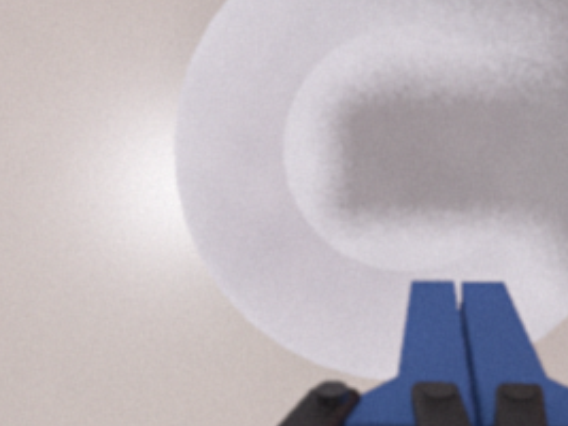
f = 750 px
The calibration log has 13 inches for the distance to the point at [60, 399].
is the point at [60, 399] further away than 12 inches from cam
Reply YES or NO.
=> YES.
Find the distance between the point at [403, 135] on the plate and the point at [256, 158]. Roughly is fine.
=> 2 inches.
